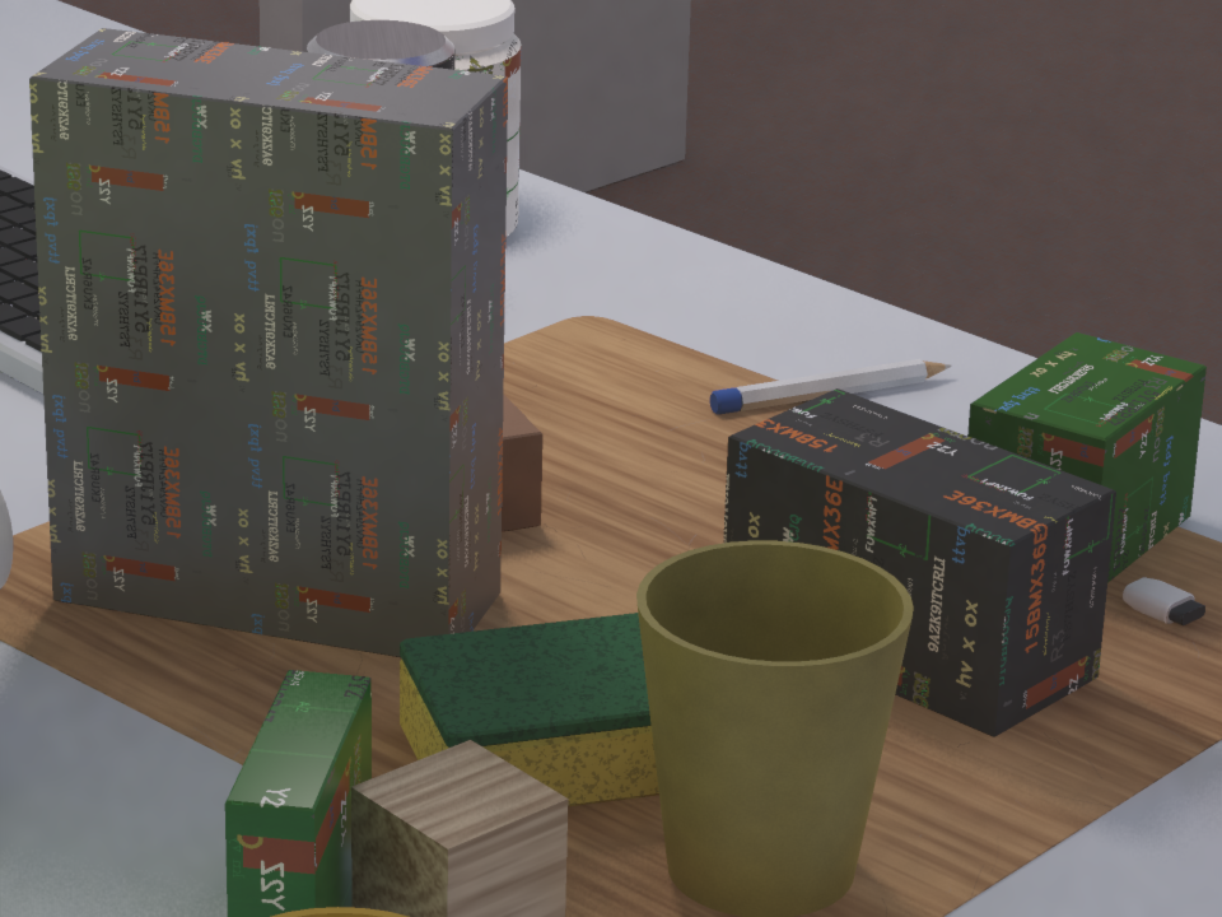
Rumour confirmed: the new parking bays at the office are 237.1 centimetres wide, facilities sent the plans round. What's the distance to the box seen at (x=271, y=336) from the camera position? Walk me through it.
True size ~ 16.8 cm
Endpoints: (41, 339), (503, 346)
Apparent size = sqrt((503 - 41)**2 + (346 - 339)**2) = 462 px
Focal length ~ 3450 px
Distance from the camera = focal length * true size / apparent size = 3450 * 16.8 / 462 = 125.5 cm
